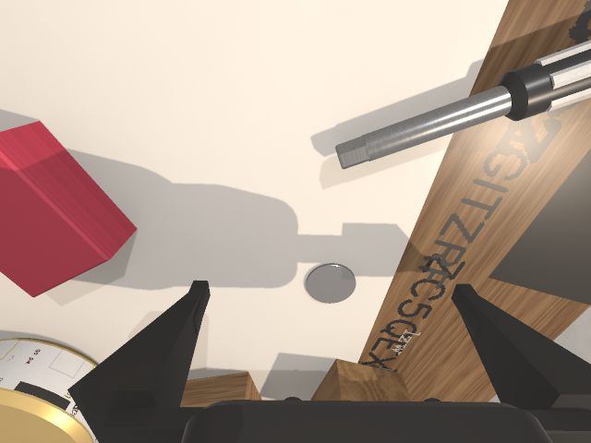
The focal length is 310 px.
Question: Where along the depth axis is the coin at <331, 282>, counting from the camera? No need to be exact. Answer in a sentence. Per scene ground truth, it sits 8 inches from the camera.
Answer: The answer is 8 inches.

